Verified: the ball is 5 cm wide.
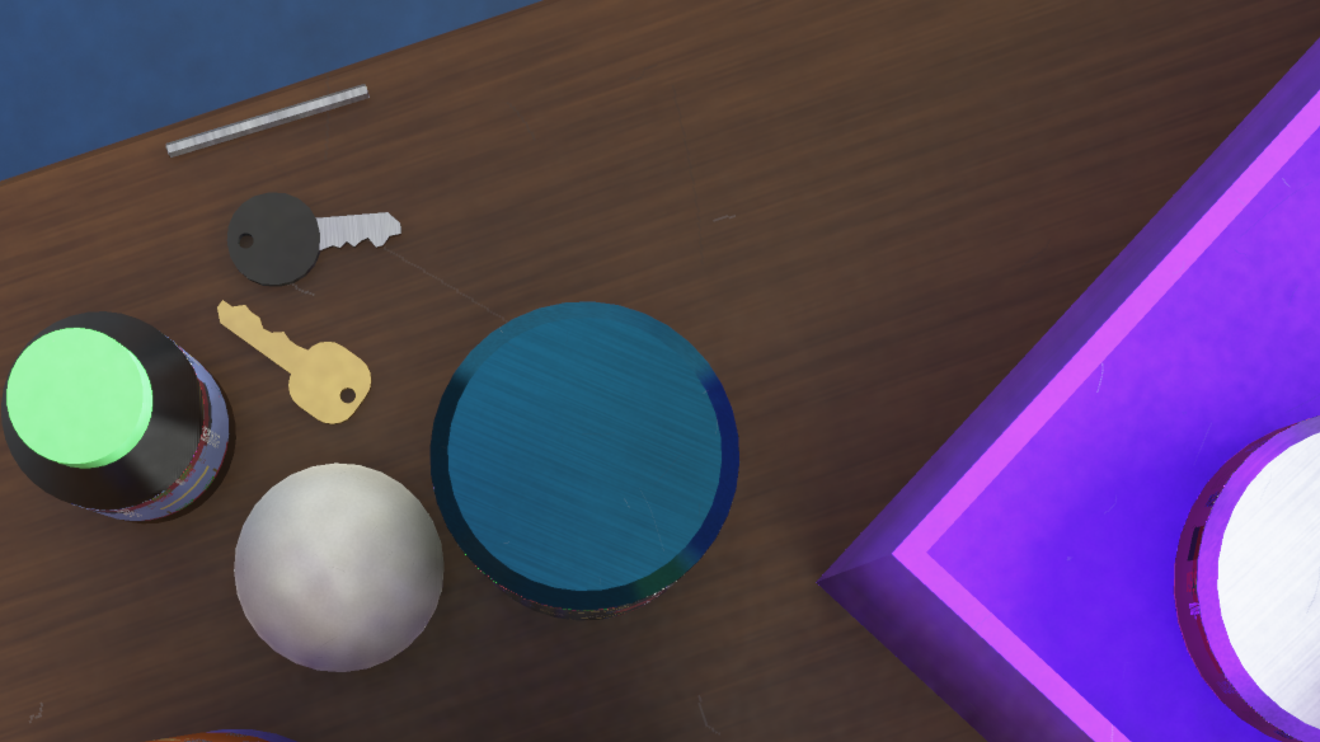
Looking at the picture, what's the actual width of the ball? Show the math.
Actual size = 5.0 cm (your figure)
So the width is 5.0 cm.
